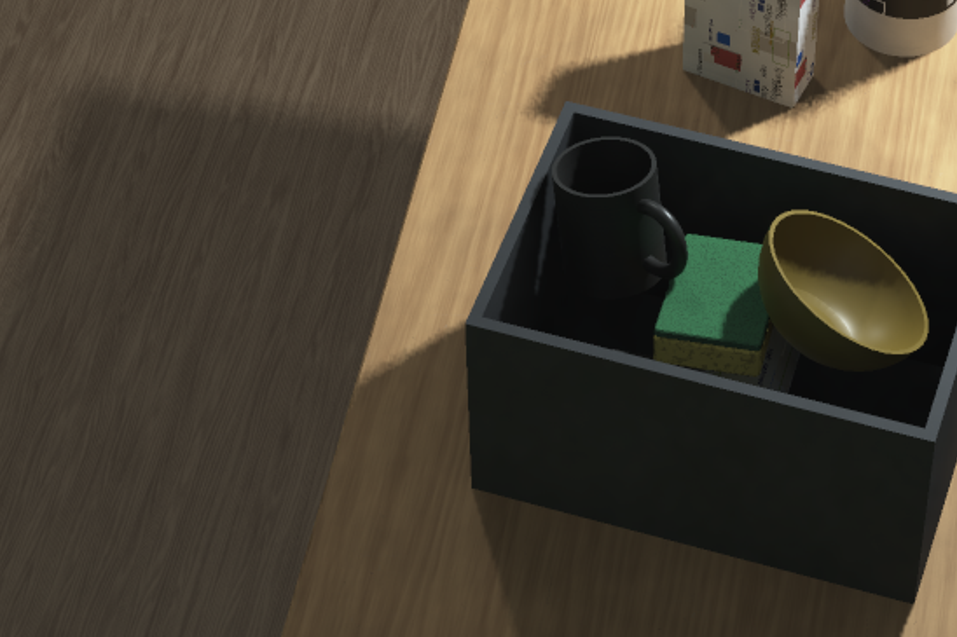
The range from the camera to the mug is 203 cm.
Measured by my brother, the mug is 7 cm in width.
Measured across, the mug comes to 7 cm.
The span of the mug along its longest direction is 10 cm.
